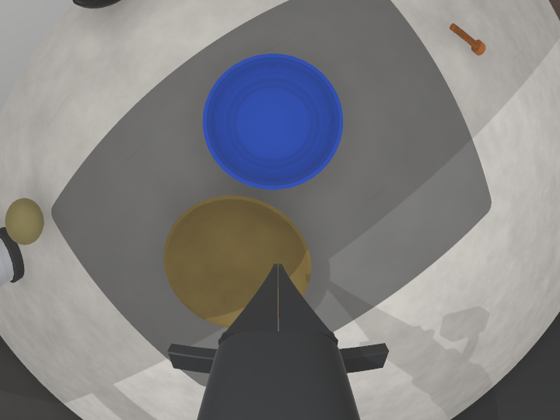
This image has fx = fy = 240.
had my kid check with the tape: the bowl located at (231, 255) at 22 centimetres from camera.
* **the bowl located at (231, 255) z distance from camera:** 22 centimetres.
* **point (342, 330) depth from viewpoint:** 25.3 centimetres.
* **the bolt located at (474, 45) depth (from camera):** 17 centimetres.
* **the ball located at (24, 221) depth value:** 16.4 centimetres.
